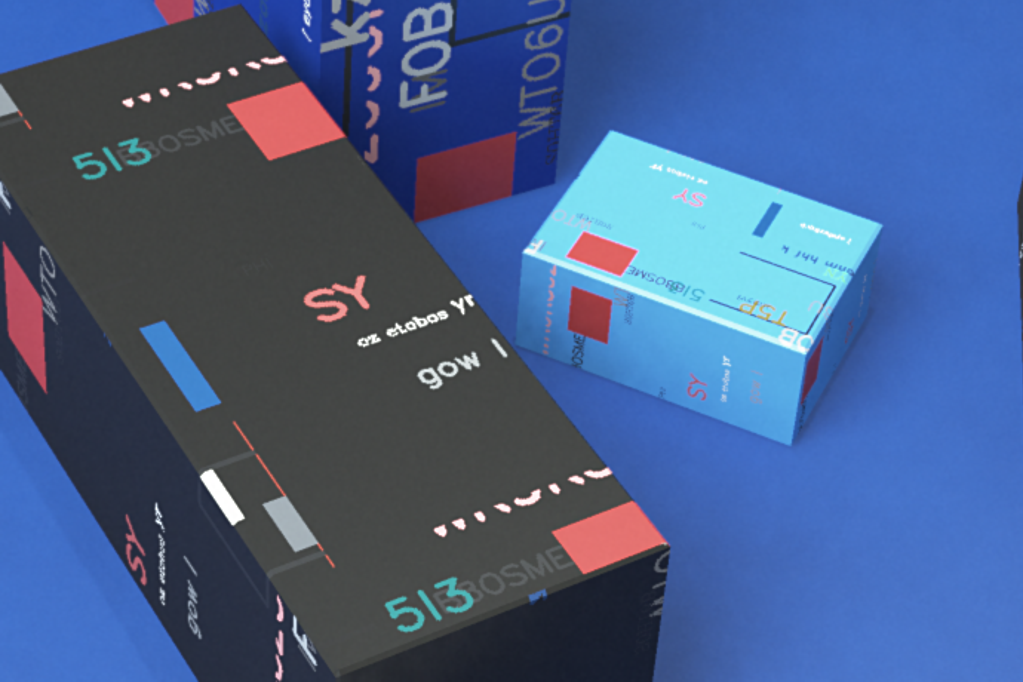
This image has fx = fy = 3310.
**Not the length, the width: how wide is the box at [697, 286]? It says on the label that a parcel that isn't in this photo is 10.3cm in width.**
7.1cm

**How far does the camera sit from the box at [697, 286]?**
69.3cm

